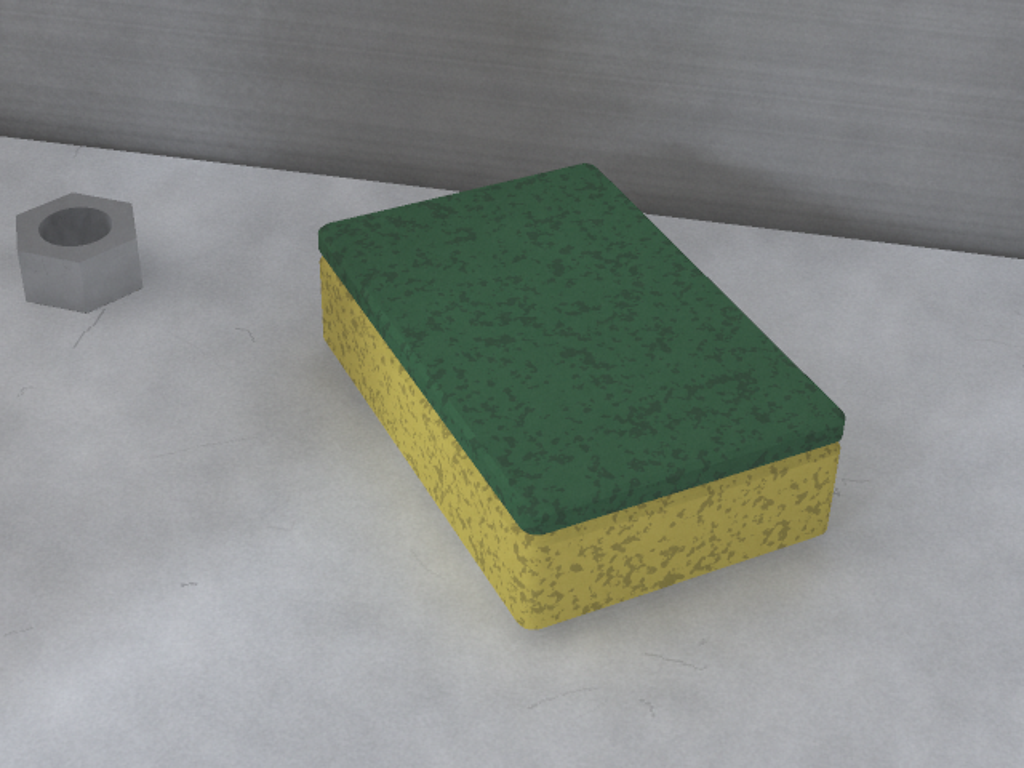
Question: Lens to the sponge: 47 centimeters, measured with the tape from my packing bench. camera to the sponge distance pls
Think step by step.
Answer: Depth: about 47.0 cm (from the question)
No estimate is needed, so the answer is 47.0 cm.
